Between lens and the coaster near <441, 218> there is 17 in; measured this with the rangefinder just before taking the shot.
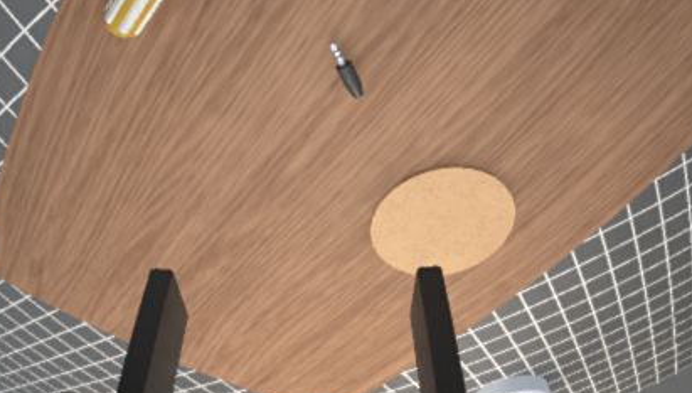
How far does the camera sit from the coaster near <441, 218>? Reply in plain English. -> It's 17 in, as stated.
